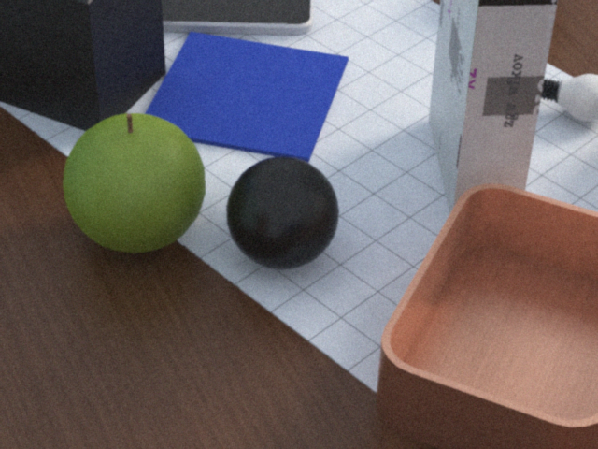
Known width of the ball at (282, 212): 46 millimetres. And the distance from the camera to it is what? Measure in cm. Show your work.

True span: about 4.6 cm, as given
Endpoints: (226, 212), (338, 212)
Span in pixels = 338 - 226 = 112 px
Focal length: about 1340 px
Distance from the camera = focal length * true span / span in pixels = 1340 * 4.6 / 112 = 55.0 cm
